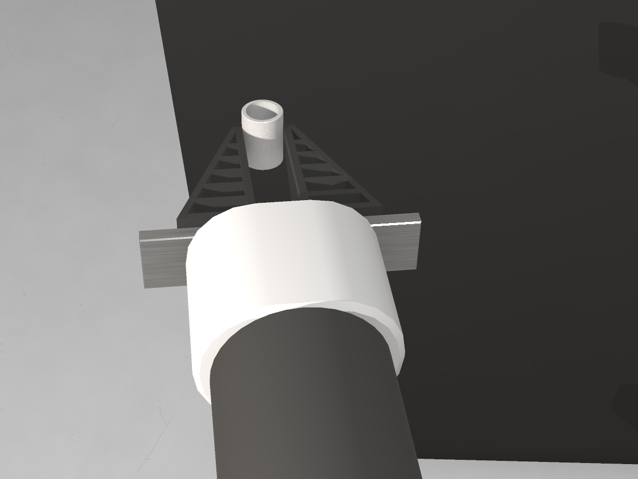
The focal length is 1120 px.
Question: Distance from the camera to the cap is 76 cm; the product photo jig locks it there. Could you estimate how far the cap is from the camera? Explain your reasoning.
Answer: Depth = 76.0 cm (from the question)
So the depth is 76.0 cm.
